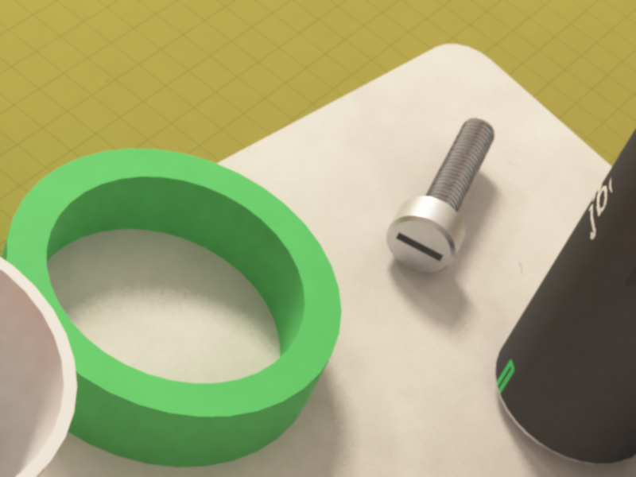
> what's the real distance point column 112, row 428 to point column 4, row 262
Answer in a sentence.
They're about 9.2 centimeters apart.
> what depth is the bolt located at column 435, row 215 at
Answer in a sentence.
The bolt located at column 435, row 215 sits about 64 centimeters away.
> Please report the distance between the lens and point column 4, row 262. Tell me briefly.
Estimated at 48.5 centimeters.
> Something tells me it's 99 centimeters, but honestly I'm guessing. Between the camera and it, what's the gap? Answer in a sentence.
It's about 48.5 centimeters away.
